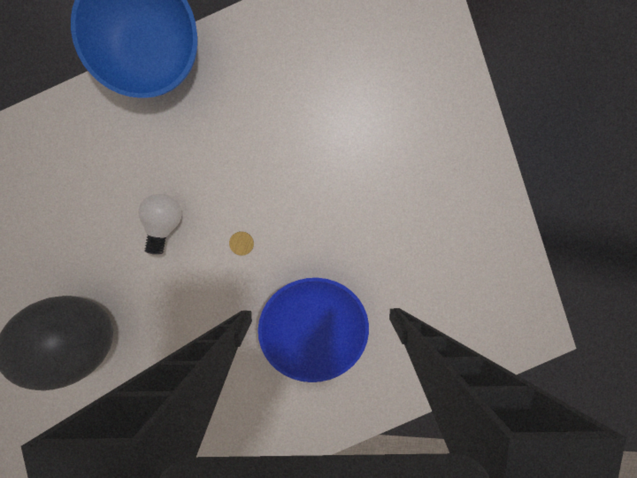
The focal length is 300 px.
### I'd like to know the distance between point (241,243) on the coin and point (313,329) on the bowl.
0.098 meters.

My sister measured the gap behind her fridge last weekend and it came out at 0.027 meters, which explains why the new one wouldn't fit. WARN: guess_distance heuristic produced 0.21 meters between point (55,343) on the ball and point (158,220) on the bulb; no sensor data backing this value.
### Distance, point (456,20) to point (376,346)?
0.278 meters.

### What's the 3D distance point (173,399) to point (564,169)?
0.329 meters.

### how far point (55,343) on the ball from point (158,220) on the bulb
0.103 meters.

